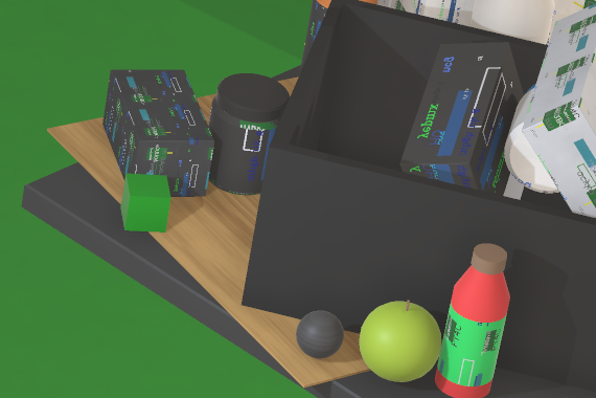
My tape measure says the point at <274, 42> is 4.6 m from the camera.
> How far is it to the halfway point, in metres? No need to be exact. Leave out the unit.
2.3
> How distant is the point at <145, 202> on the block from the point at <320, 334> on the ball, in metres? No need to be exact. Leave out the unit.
0.2
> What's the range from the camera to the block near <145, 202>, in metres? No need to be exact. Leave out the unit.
2.9
